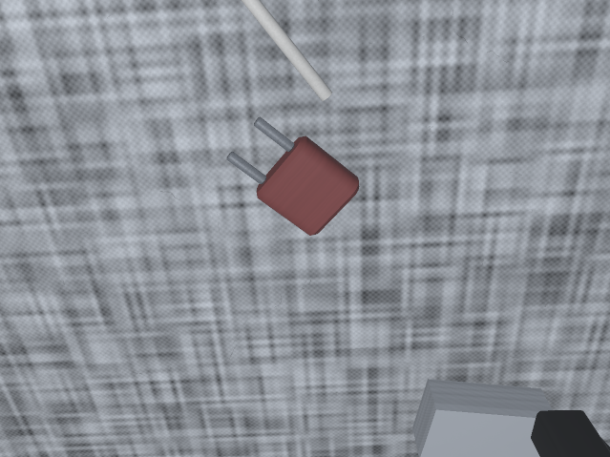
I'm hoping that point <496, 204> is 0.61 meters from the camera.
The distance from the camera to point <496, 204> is 0.23 meters.
